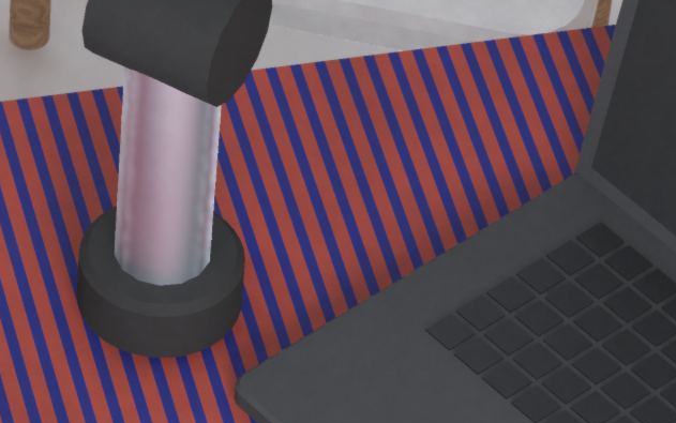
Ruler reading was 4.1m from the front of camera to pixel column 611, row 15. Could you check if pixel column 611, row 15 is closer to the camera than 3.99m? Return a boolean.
false
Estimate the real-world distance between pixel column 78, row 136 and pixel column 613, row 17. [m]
1.38m
